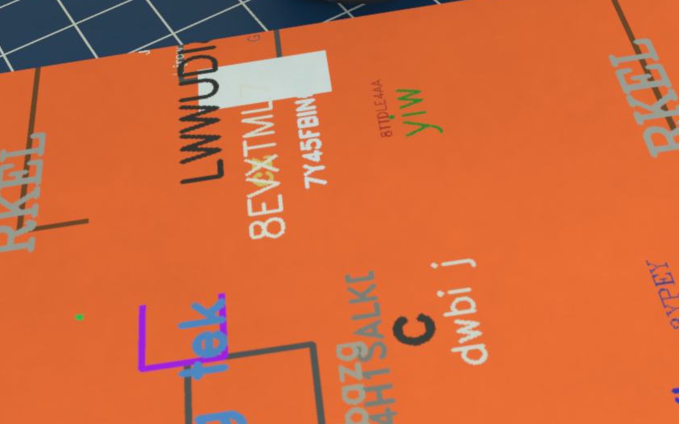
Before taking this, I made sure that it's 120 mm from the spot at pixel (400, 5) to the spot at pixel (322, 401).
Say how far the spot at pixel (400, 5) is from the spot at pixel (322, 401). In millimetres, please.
120 mm
